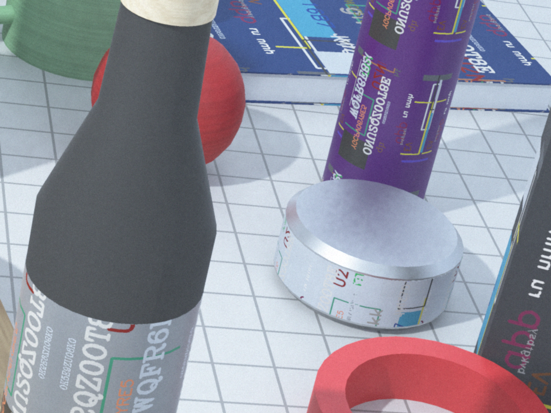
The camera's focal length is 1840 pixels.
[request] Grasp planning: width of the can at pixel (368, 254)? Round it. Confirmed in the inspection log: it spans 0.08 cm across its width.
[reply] Roughly 0.08 meters. The 0.08 cm figure must have the wrong number or unit.
